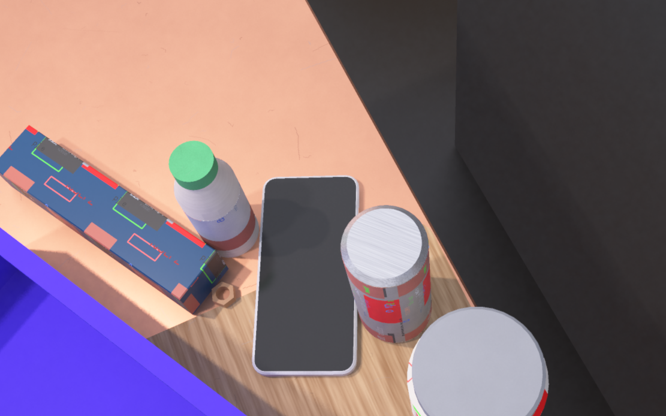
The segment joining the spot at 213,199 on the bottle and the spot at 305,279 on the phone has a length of 10.4 centimetres.
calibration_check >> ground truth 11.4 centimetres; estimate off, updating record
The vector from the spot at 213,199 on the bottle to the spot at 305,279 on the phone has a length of 11.4 centimetres.
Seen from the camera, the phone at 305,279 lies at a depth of 74.4 centimetres.
